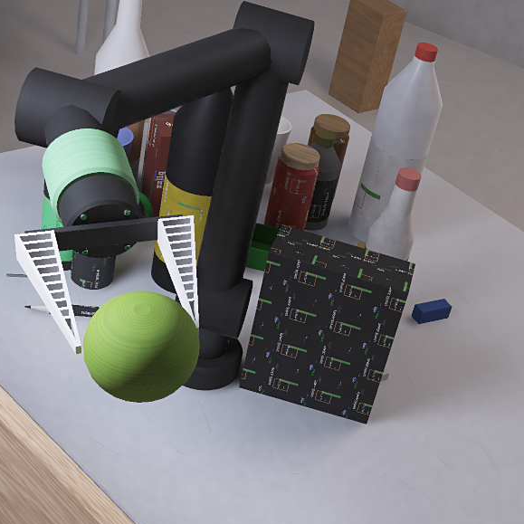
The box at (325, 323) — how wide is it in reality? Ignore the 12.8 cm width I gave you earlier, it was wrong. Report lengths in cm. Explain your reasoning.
Distance from the camera ≈ 116.7 cm
Opposite edges: (257, 304), (391, 344)
Size in pixels = √((391 − 257)² + (344 − 304)²) = 140 px
Focal length ≈ 1030 px
Actual size = distance from the camera × size in pixels ÷ focal length = 116.7 × 140 ÷ 1030 = 15.9 cm
